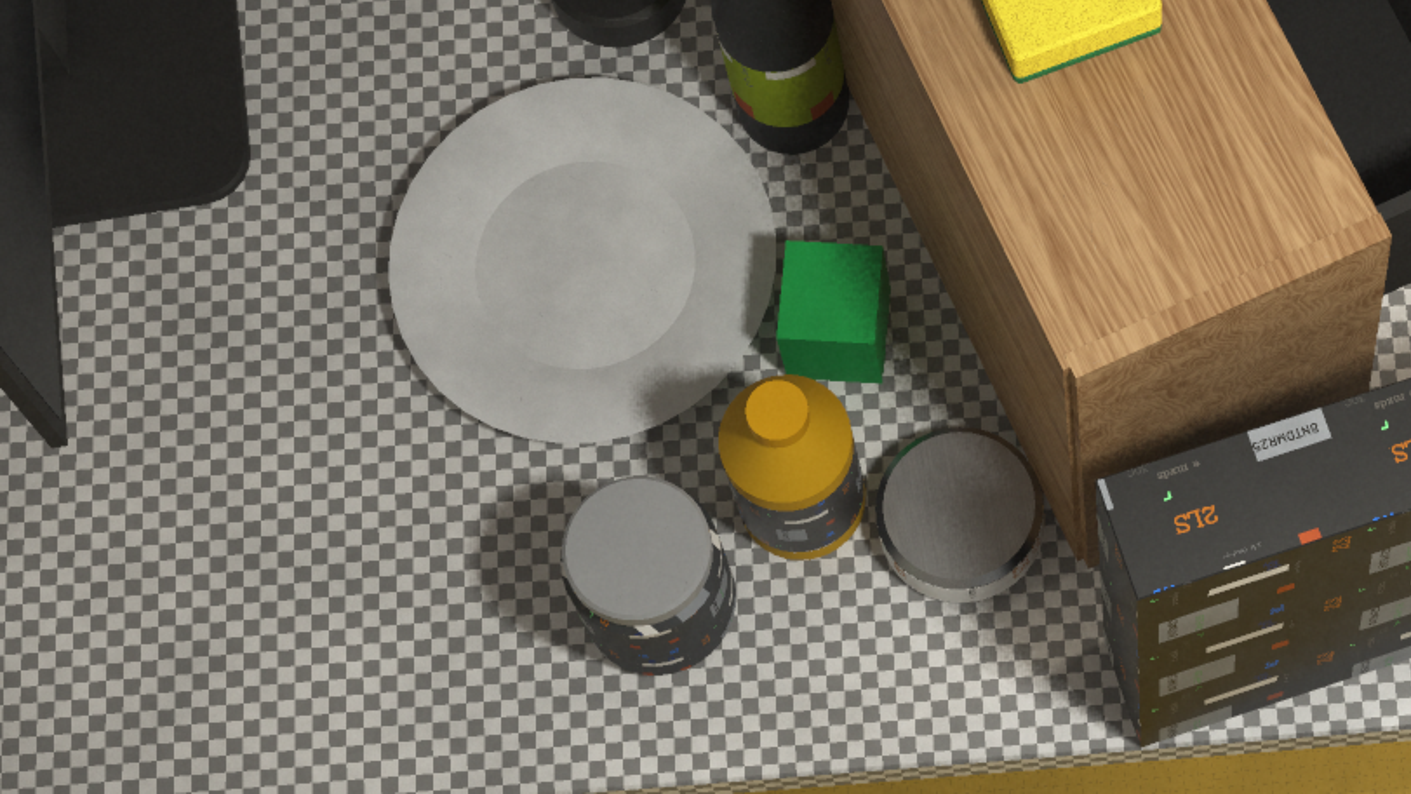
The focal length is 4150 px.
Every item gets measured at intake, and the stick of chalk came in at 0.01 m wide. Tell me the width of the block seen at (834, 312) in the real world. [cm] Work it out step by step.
Depth ≈ 210.1 cm
Endpoints: (781, 307), (888, 316)
Size in the image = sqrt((888 - 781)^2 + (316 - 307)^2) = 107 px
Real size = depth * size in the image / focal length = 210.1 * 107 / 4150 = 5.4 cm
